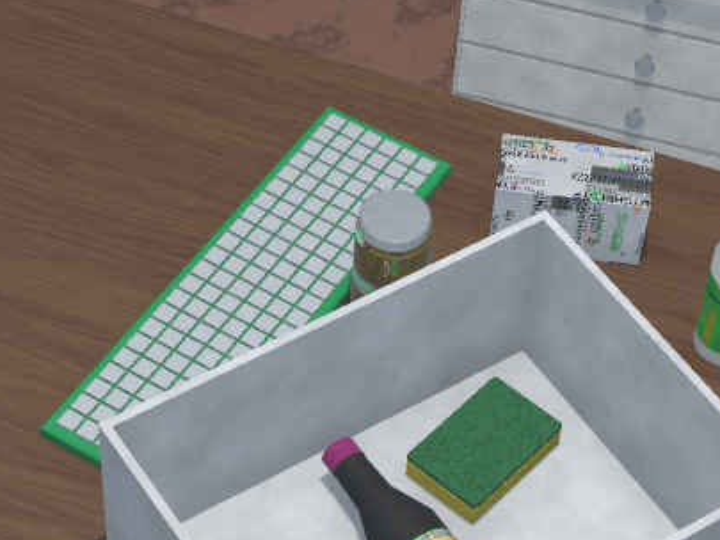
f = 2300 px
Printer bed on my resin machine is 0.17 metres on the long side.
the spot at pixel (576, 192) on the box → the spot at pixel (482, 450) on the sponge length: 0.26 metres
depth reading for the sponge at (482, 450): 1.83 metres
